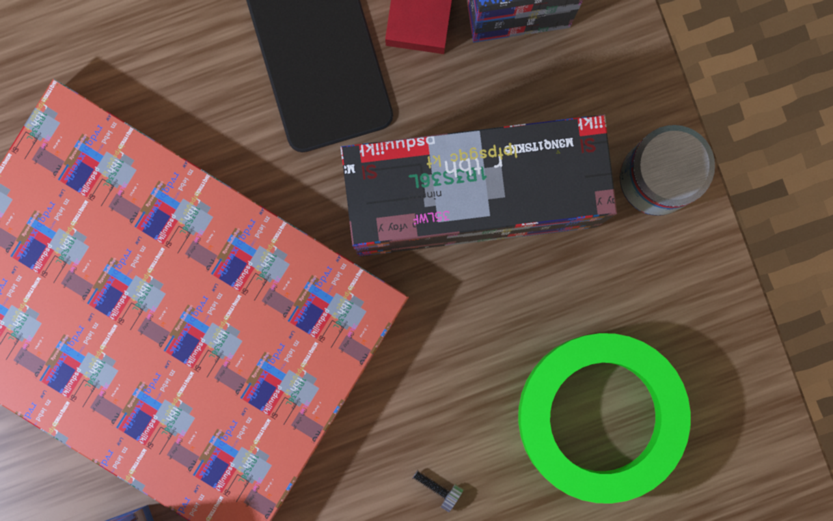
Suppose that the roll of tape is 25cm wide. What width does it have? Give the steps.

Actual size ~ 25.0 cm (as stated)
No estimate is needed, so the answer is 25.0 cm.
